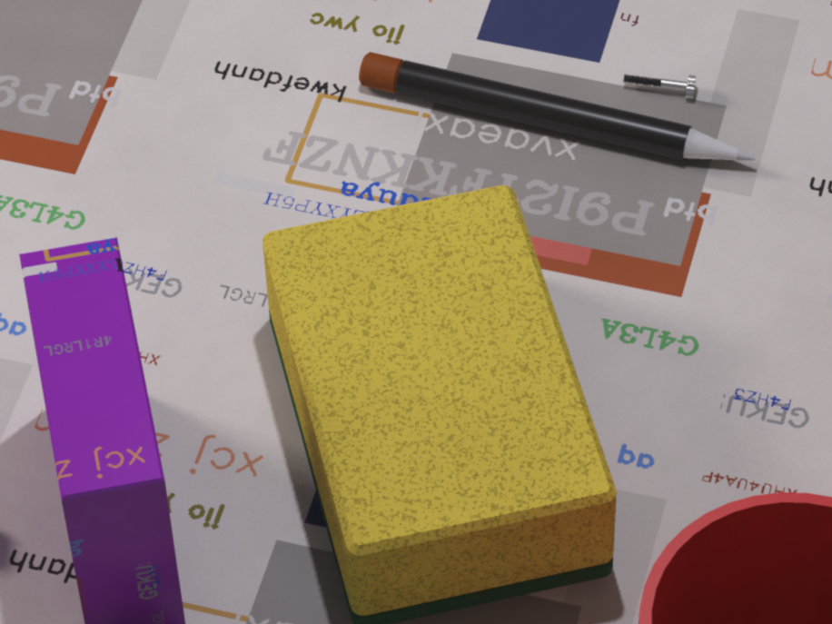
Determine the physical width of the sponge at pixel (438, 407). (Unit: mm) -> 80 mm
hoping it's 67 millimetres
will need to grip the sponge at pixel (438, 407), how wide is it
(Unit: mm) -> 80 mm
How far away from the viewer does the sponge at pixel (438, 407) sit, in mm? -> 898 mm
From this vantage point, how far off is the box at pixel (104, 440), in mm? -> 853 mm
